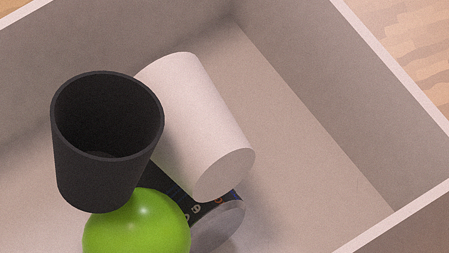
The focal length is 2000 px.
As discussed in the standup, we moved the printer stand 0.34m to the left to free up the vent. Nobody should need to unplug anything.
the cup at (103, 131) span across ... 0.08m
